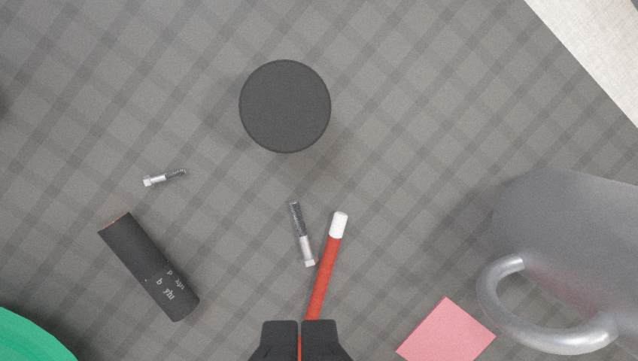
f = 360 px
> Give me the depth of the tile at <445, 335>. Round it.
24 centimetres.
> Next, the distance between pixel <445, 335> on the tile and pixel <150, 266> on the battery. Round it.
19 centimetres.
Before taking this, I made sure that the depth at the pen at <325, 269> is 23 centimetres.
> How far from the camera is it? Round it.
23 centimetres.
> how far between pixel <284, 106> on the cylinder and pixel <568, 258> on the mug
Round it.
16 centimetres.
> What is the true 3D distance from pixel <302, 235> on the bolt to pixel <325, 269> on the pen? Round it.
3 centimetres.
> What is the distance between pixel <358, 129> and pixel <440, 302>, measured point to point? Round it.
13 centimetres.
